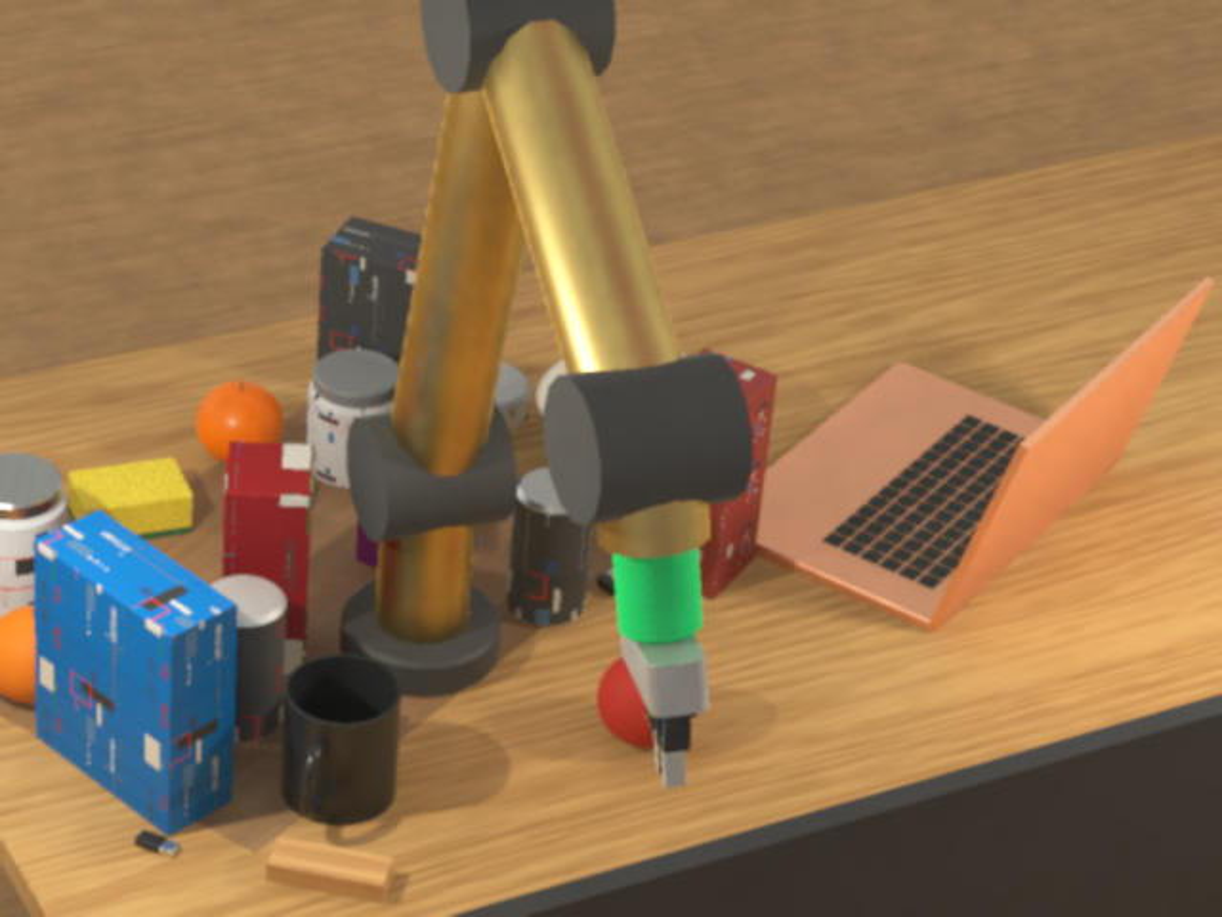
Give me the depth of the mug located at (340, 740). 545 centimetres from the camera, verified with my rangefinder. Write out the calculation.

Depth = 545.0 cm (as stated)
So the depth is 545.0 cm.
